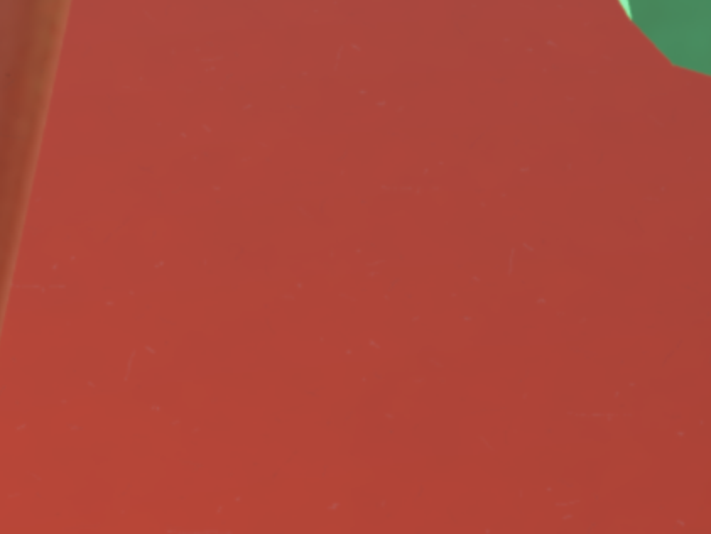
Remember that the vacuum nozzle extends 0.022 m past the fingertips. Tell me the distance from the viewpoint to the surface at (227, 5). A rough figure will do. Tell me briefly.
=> 3 m.
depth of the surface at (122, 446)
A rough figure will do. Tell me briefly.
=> Roughly 2.51 m.
